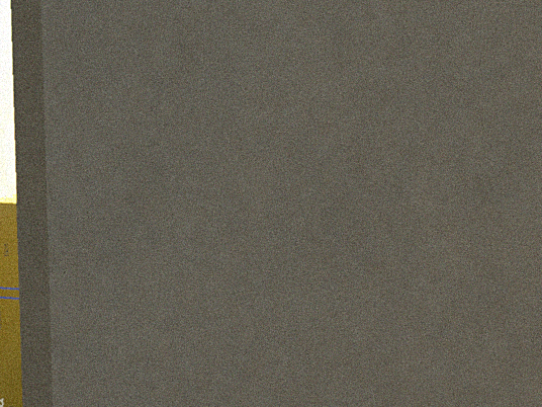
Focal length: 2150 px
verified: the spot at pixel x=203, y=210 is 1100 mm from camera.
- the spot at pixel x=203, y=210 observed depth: 1100 mm
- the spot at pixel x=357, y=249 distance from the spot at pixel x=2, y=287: 467 mm
